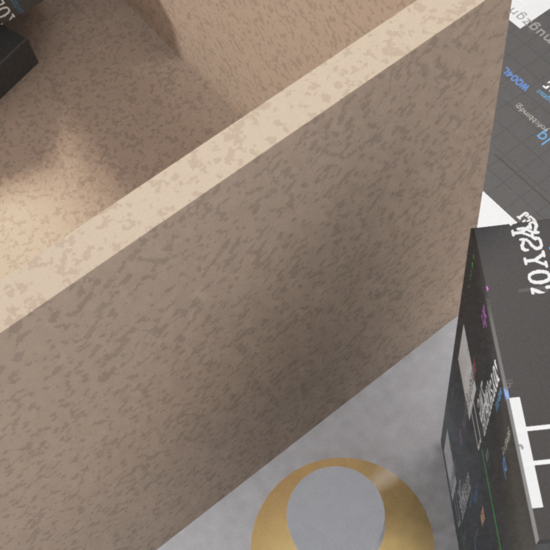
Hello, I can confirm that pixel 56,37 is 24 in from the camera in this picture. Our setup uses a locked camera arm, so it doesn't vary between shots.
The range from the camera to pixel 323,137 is 11 in.
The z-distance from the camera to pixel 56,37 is 24 in.
